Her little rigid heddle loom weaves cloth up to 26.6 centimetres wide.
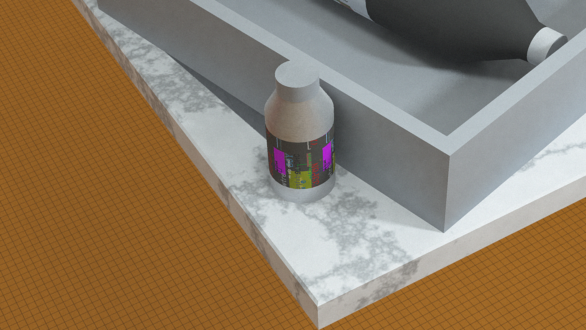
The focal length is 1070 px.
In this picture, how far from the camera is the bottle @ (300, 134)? 73.3 centimetres
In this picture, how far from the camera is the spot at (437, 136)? 71.5 centimetres
